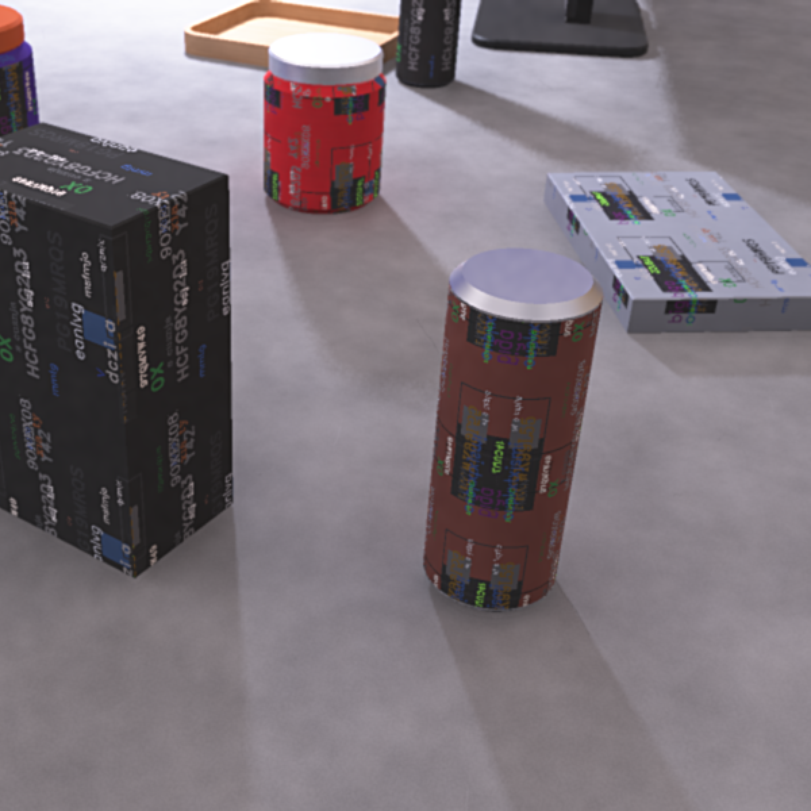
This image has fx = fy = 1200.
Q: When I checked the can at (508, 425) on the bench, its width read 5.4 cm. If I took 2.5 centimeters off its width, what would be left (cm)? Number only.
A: 2.9
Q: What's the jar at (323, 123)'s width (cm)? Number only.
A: 8.3
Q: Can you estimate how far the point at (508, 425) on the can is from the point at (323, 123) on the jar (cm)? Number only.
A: 42.3
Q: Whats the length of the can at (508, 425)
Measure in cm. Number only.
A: 14.7
